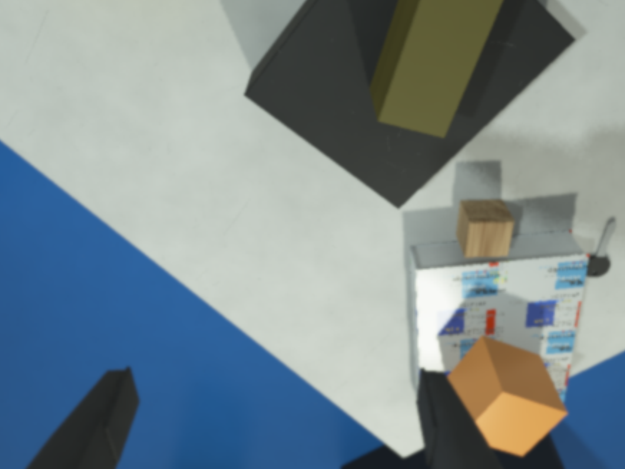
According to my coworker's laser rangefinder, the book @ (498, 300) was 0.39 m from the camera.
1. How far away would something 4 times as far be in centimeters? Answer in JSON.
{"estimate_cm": 156}
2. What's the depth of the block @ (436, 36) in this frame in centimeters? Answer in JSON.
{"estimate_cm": 22.7}
